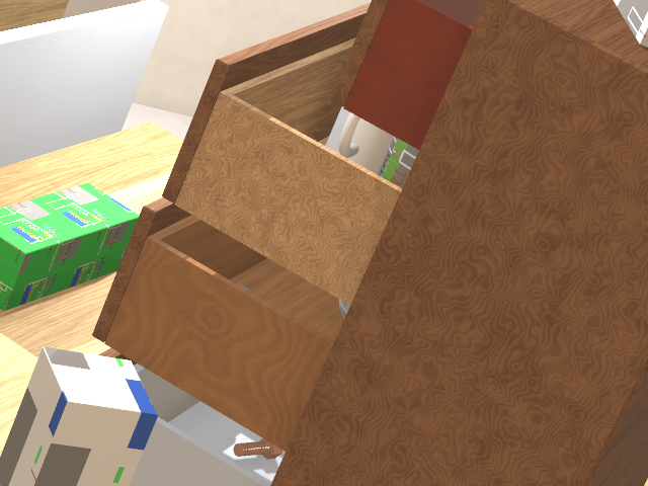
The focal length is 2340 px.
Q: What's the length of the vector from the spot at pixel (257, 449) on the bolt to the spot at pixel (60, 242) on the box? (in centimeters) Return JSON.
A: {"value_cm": 30}
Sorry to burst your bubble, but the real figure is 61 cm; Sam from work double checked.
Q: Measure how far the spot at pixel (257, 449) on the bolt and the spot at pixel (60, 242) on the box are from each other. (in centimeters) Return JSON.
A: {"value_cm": 61}
